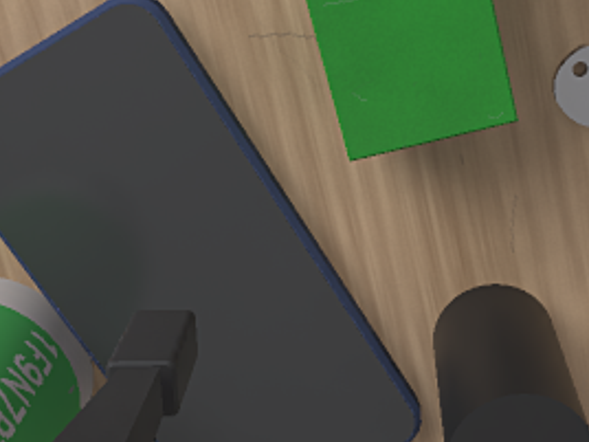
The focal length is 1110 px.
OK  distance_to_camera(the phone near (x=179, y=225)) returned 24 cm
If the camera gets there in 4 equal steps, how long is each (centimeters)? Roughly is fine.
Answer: That would be 6 cm.
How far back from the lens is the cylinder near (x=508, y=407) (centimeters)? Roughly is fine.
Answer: It's 20 cm away.
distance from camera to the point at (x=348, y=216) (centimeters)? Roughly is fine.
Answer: 24 cm from the camera.
